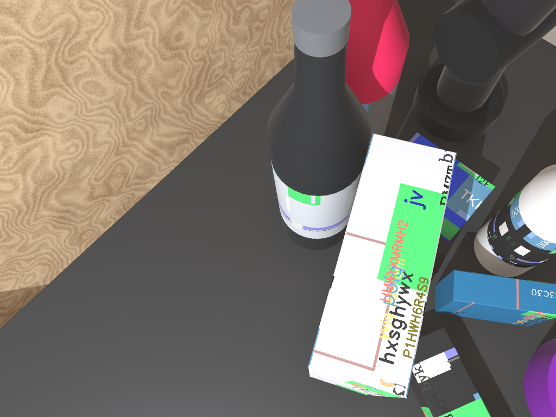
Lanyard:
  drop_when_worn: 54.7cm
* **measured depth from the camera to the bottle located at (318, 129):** 30.2cm
